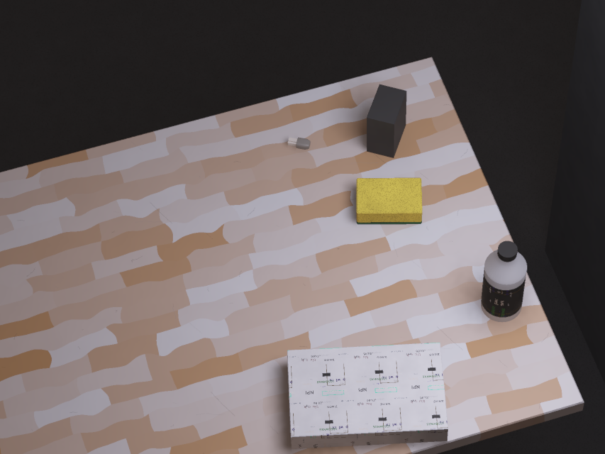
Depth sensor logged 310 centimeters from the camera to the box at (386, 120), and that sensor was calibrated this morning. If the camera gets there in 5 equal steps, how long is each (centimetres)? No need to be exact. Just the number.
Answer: 62
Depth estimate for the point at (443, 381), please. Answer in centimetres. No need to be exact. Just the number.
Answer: 290
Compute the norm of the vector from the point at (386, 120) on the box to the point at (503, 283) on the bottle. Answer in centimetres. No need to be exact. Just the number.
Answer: 37
